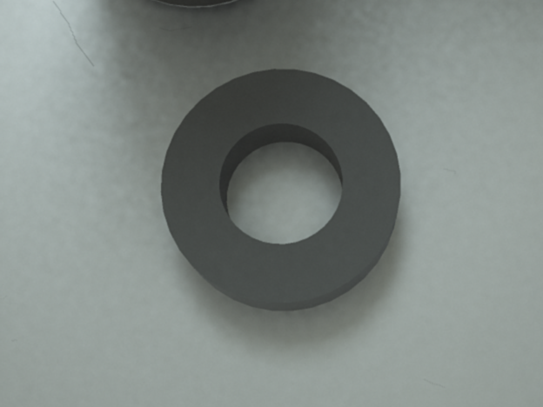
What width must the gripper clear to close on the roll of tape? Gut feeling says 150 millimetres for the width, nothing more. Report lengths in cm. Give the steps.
Depth ≈ 28.9 cm
Edges: (197, 103), (367, 272)
Apparent size = √((367 - 197)² + (272 - 103)²) = 240 px
Focal length ≈ 1120 px
Real size = depth · apparent size / focal length = 28.9 · 240 / 1120 = 6.2 cm
